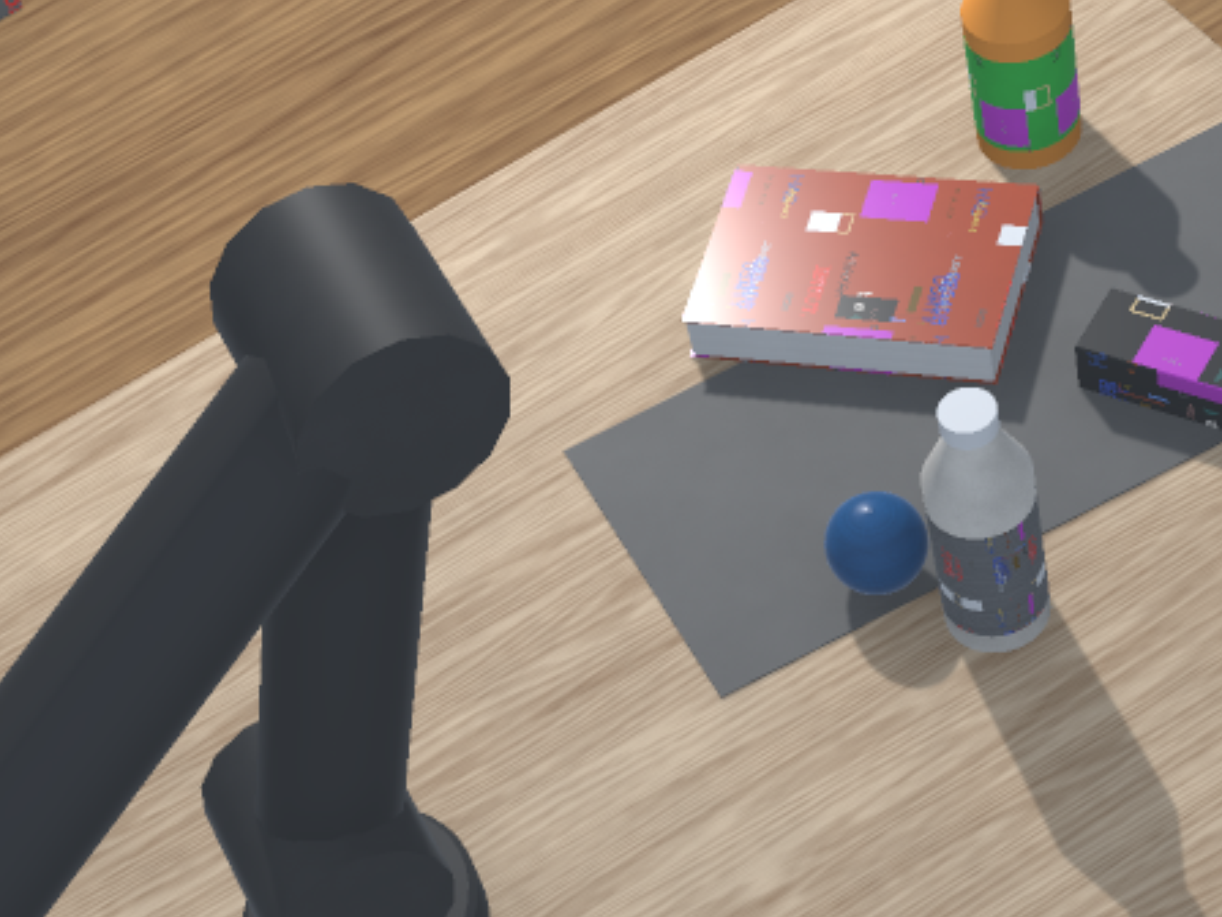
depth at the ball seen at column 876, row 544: 160 centimetres
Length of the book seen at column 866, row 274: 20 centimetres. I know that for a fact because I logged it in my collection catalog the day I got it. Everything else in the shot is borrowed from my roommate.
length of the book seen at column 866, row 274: 20 centimetres
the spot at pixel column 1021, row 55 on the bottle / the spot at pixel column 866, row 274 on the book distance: 16 centimetres
